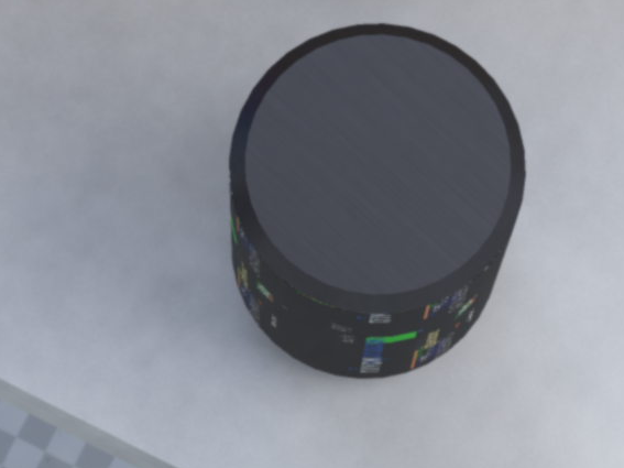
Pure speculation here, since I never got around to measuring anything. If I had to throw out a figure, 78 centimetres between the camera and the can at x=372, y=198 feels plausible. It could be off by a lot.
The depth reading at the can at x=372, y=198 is 90 centimetres.
